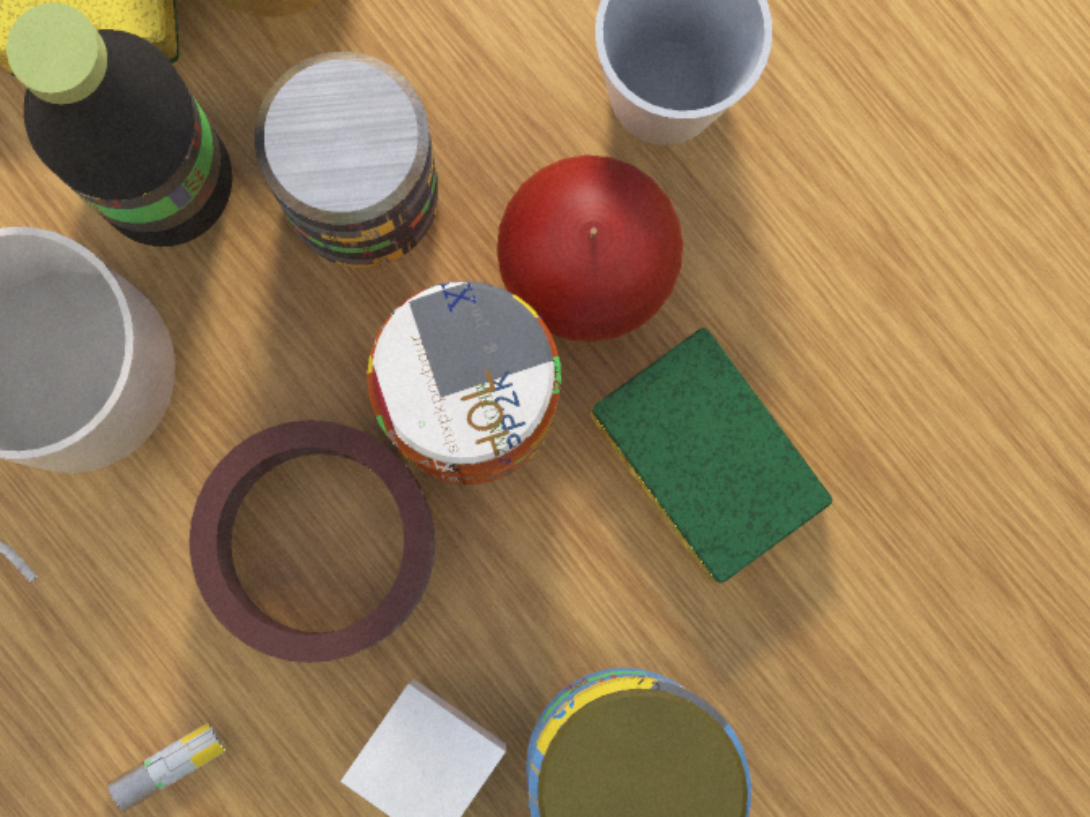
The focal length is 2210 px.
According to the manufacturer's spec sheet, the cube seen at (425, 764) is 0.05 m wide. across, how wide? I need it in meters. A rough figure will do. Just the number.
0.05
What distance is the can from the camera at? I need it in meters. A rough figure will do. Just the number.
0.89
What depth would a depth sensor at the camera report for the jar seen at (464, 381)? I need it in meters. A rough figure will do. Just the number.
0.88
